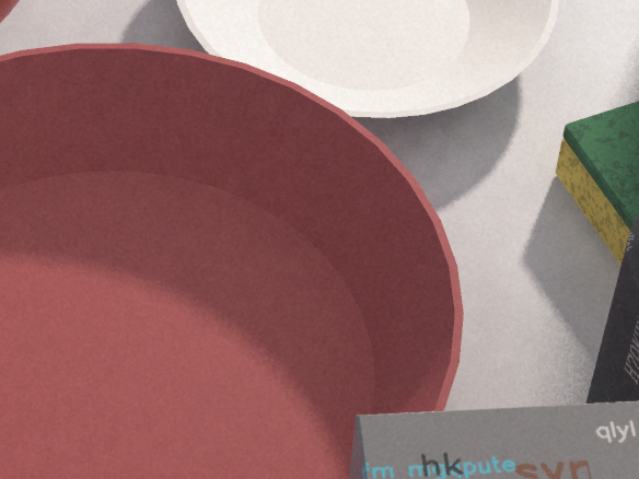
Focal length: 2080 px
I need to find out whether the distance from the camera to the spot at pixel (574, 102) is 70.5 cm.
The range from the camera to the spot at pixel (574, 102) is 83.1 cm.
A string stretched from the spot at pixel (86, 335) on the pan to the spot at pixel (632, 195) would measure 20.5 cm.
